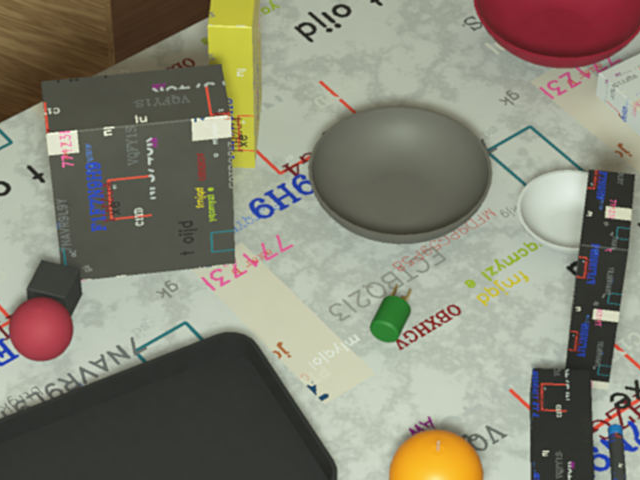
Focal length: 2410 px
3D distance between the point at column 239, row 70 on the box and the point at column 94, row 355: 0.28 m.
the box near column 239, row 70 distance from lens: 2.13 m.
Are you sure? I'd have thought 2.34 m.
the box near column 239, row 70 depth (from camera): 2.13 m.
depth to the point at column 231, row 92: 2.15 m.
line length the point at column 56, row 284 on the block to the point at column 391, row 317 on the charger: 0.29 m.
